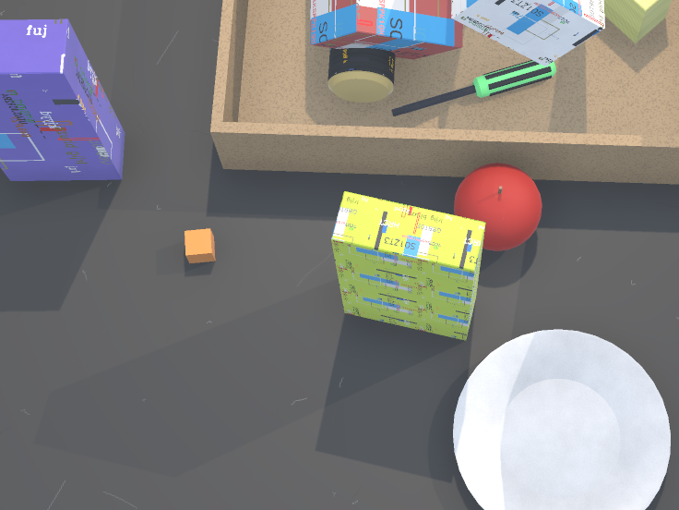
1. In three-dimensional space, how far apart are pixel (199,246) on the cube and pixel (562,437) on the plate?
About 31.5 centimeters.
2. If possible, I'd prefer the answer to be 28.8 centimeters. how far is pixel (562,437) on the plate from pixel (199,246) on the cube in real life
About 31.5 centimeters.
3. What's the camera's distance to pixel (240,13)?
About 113.3 centimeters.
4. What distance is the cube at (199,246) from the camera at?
About 109.3 centimeters.
